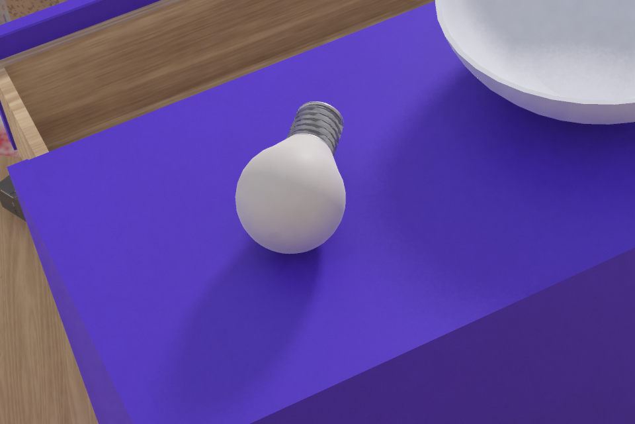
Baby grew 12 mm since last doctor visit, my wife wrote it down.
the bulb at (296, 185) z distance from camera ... 662 mm
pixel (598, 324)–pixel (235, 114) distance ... 226 mm
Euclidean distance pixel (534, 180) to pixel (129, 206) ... 209 mm
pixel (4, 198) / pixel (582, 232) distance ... 648 mm
